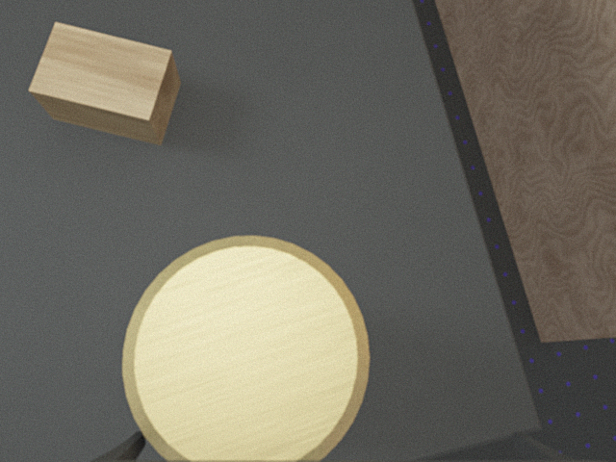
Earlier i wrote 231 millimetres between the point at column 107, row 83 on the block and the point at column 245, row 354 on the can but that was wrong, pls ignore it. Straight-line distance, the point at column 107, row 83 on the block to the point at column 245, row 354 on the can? 170 millimetres.
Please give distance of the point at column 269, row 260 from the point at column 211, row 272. 16 millimetres.
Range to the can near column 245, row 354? 144 millimetres.
